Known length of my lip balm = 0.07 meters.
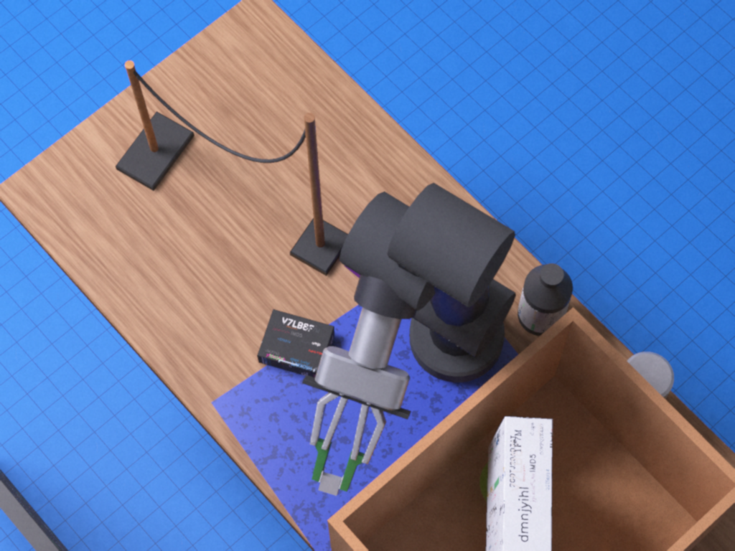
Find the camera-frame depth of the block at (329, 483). Depth: 1.89 meters.
